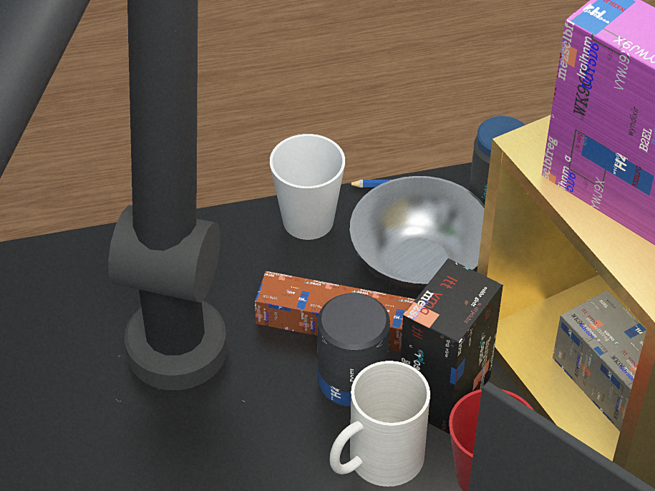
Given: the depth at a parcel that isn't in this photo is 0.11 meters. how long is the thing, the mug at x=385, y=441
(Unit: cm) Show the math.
Distance ~ 152.8 cm
Edge pixels: (369, 482), (404, 364)
Apparent span = sqrt((404 - 369)**2 + (482 - 364)**2) = 123 px
Focal length ~ 1520 px
Physical span = distance * apparent span / focal length = 152.8 * 123 / 1520 = 12.4 cm
